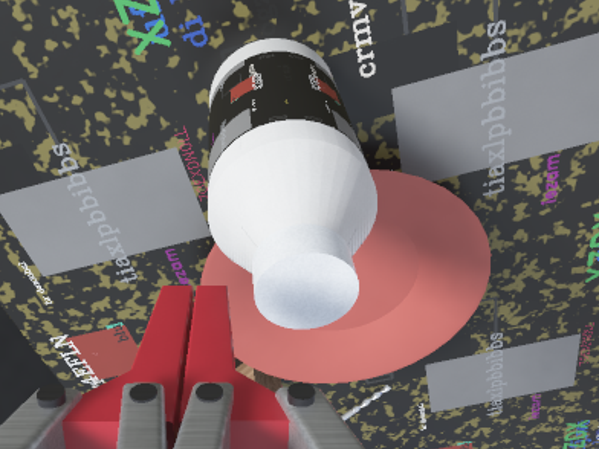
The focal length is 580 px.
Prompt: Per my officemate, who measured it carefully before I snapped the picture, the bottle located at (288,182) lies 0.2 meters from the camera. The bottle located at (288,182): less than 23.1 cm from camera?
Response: Yep

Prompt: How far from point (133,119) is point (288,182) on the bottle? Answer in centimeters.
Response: 13.7 cm

